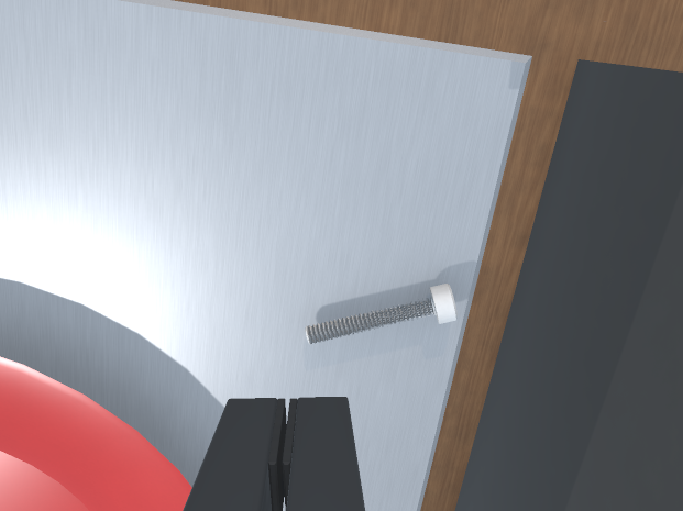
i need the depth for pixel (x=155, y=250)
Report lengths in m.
0.175 m
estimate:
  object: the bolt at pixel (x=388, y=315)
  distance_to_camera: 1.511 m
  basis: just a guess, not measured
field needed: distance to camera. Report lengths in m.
0.175 m
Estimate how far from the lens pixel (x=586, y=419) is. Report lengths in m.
0.782 m
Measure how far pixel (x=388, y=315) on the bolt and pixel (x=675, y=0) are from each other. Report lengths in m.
1.005 m
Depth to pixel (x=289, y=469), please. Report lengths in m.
0.089 m
